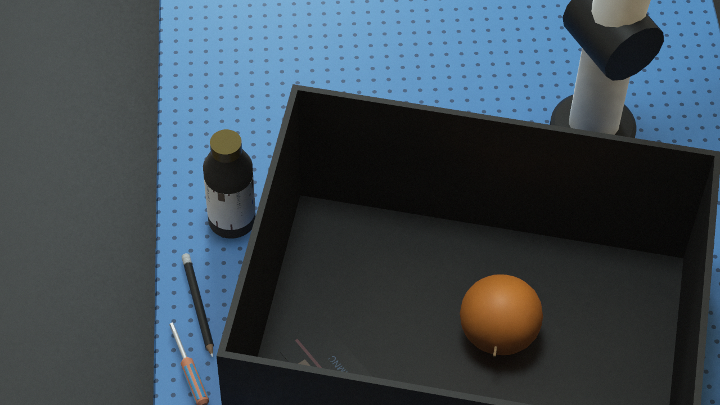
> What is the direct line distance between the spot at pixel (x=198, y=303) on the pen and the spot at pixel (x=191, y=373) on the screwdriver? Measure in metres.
0.08
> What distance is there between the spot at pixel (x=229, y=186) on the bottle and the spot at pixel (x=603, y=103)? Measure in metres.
0.38
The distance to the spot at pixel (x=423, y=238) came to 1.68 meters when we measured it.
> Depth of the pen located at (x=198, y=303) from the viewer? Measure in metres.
1.62
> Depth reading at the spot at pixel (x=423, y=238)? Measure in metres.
1.68
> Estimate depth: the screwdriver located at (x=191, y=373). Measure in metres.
1.57
